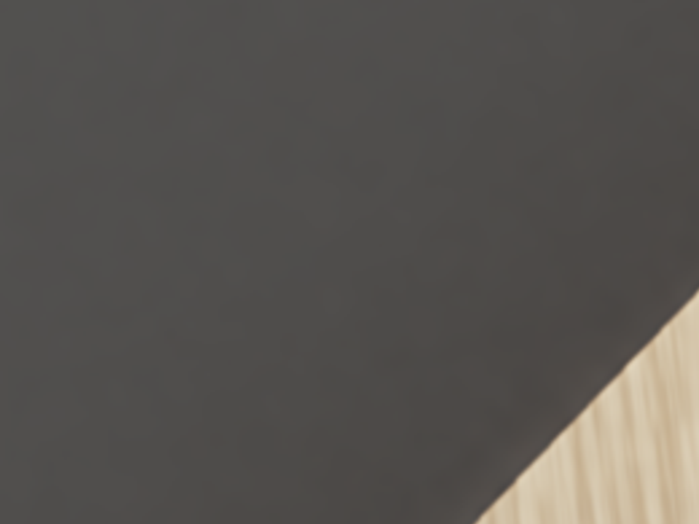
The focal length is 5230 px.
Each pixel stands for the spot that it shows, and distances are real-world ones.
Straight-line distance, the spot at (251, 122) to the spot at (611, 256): 2.7cm.
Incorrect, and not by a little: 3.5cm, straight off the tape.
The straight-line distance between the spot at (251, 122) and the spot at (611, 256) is 3.5cm.
